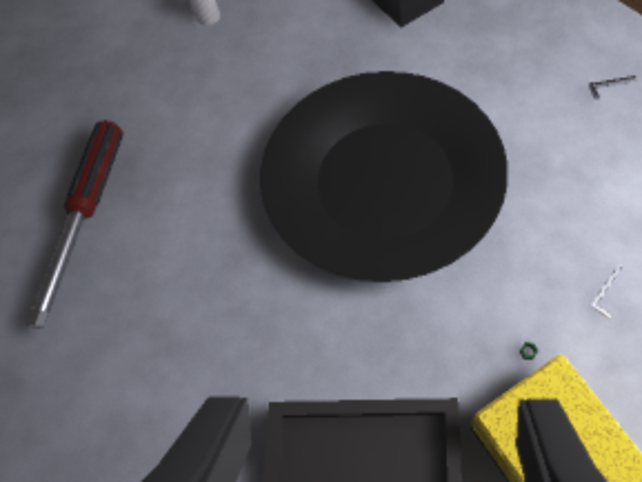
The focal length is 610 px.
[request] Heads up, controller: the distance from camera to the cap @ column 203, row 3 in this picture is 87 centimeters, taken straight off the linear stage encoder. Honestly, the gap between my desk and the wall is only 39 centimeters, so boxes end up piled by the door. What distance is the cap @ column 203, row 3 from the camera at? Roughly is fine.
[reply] 87 centimeters.
